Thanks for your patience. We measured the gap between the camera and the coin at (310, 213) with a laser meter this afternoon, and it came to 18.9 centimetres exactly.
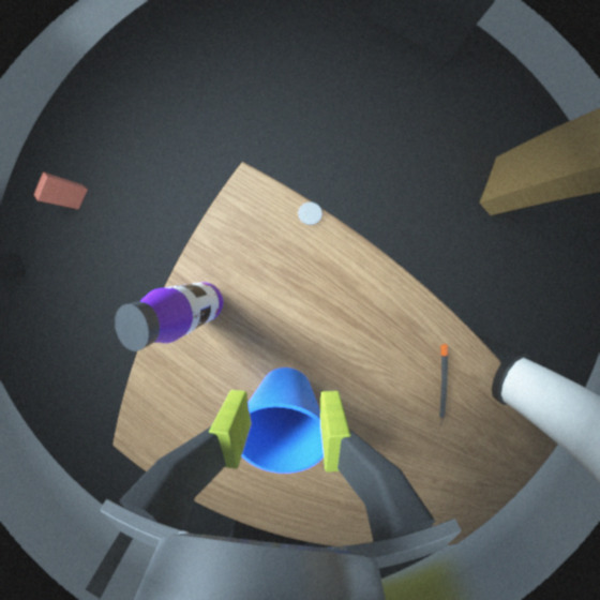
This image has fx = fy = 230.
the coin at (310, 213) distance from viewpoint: 18.9 centimetres
